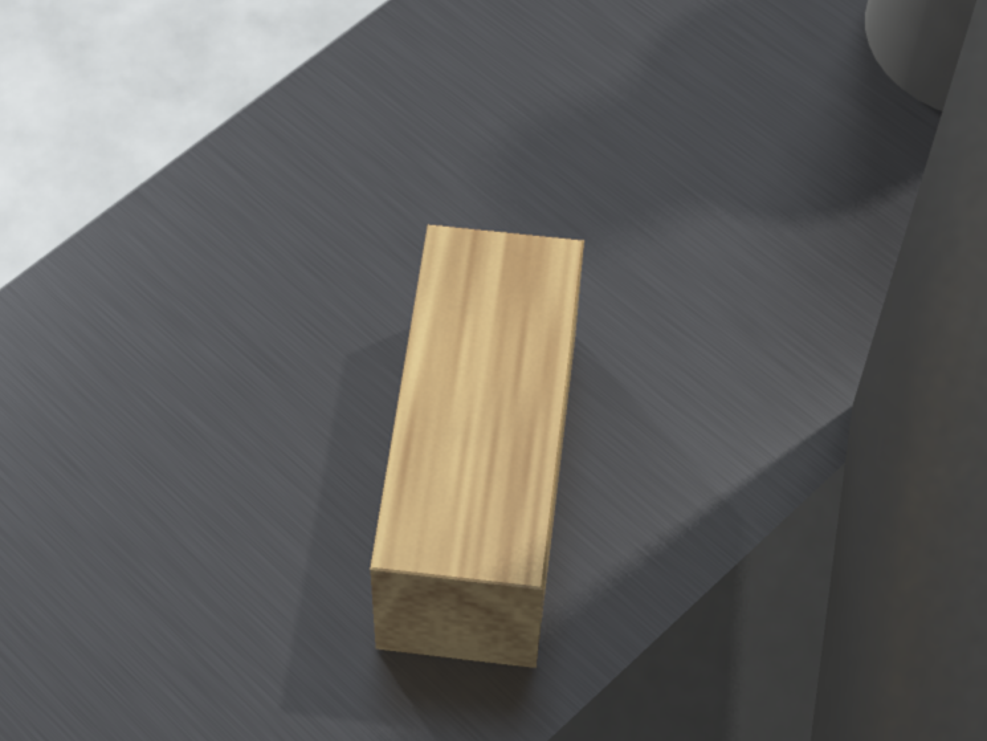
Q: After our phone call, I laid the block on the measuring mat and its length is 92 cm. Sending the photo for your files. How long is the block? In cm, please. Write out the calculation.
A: 92 cm can't be right, so I'll go by the picture.
Distance ~ 45.1 cm
Edge pixels: (448, 656), (498, 232)
Span in the image = sqrt((498 - 448)**2 + (656 - 232)**2) = 427 px
Focal length ~ 2120 px
True span = distance * span in the image / focal length = 45.1 * 427 / 2120 = 9.1 cm
